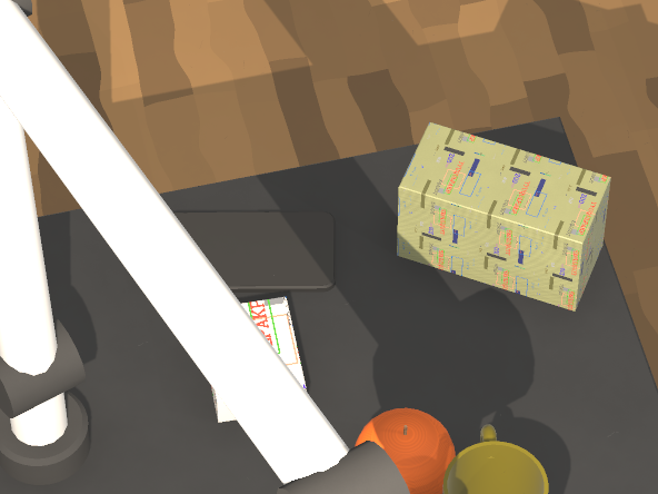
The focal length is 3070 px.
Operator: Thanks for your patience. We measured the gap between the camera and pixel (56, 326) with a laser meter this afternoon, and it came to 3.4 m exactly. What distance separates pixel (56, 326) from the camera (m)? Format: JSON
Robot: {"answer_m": 3.4}
